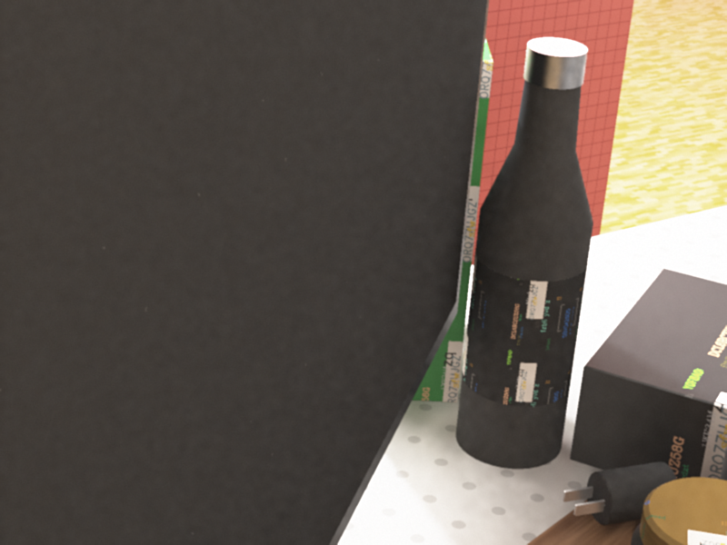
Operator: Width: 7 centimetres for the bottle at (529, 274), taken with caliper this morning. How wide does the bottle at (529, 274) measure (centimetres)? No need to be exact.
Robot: 7
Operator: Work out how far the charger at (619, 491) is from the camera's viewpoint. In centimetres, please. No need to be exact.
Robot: 93
